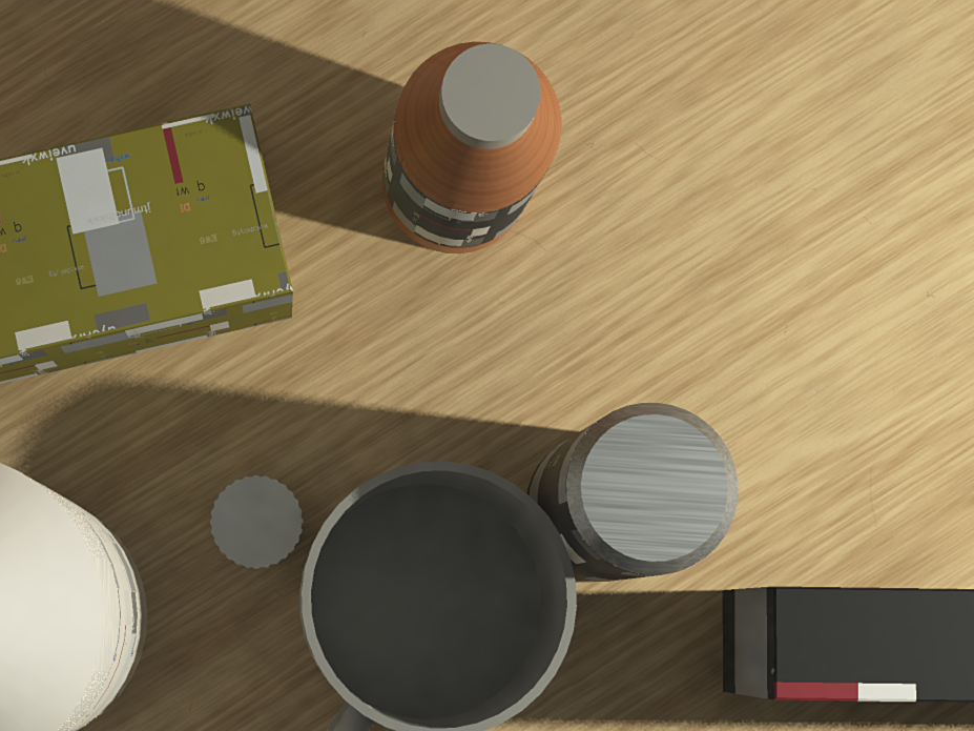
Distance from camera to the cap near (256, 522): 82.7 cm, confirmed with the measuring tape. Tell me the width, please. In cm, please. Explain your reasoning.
Depth ≈ 82.7 cm (from the question)
Opposite edges: (213, 527), (300, 517)
Size in the image = √((300 - 213)² + (527 - 517)²) = 88 px
Focal length ≈ 2480 px
Physical size = depth × size in the image / focal length = 82.7 × 88 / 2480 = 2.9 cm
